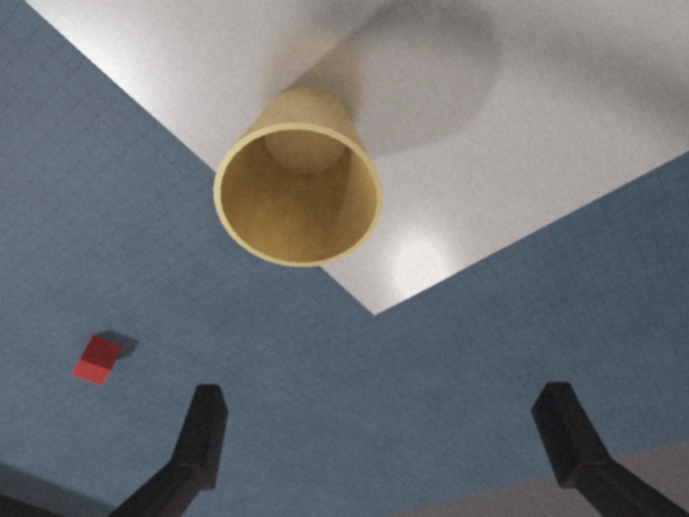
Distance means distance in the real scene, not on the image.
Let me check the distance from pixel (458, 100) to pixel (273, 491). 61.5 centimeters
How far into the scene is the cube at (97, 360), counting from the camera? 39.9 centimeters
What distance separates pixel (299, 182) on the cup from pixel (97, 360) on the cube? 27.3 centimeters
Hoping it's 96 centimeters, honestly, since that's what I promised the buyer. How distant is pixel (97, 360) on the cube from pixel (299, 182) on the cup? 27.3 centimeters
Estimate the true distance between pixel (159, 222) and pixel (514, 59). 26.6 centimeters
